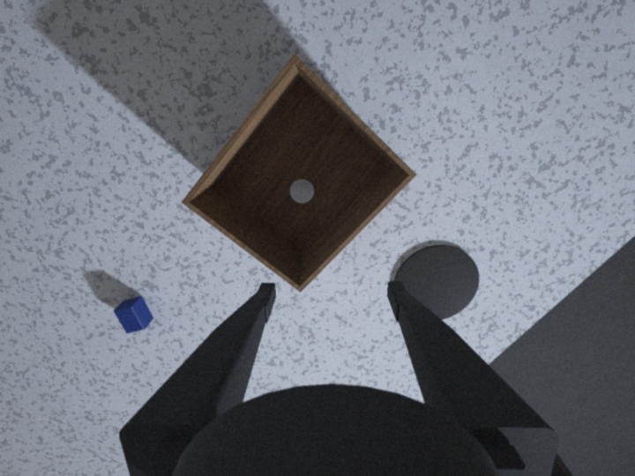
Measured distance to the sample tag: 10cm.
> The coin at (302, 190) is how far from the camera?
33.6cm
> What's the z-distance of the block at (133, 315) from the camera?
36.3cm
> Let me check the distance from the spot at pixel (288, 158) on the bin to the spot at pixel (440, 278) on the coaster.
21.9cm
